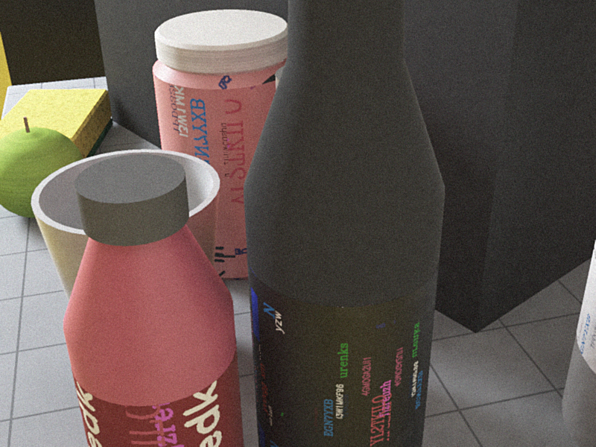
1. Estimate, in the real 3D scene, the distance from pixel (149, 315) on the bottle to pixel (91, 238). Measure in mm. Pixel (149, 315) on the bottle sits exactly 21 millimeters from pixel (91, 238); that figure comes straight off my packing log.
21
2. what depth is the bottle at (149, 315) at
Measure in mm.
166
